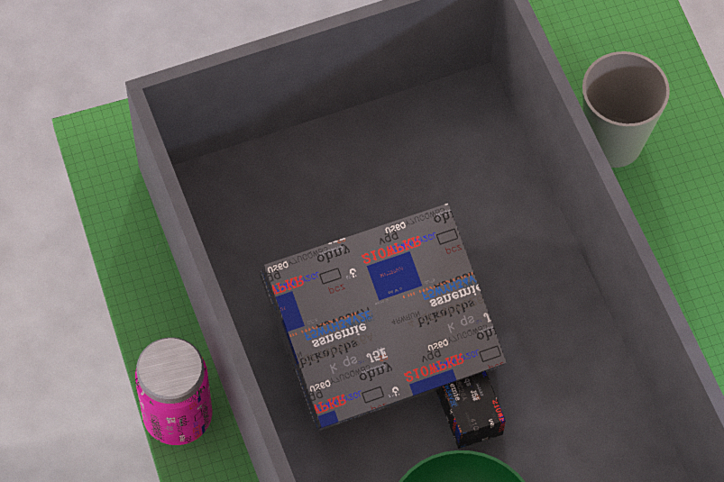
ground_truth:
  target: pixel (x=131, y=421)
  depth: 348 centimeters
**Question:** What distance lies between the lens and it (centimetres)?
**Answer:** 348 cm.

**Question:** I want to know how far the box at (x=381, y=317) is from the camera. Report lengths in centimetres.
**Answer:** About 242 cm.

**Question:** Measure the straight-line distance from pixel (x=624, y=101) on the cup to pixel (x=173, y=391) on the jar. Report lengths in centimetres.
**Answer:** About 67 cm.

